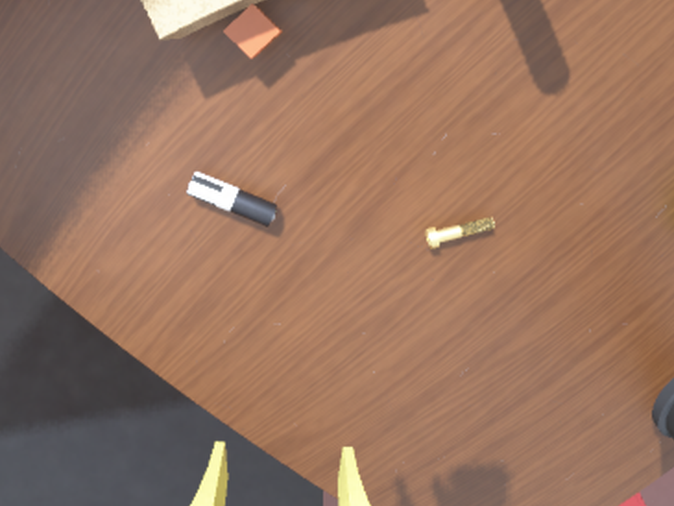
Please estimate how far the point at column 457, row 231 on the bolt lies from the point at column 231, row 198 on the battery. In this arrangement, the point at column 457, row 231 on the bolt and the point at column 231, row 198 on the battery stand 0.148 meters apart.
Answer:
0.148 meters.
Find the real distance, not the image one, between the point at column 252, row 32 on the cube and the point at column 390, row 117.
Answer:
About 0.1 meters.
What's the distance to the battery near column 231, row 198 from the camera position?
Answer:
About 0.318 meters.
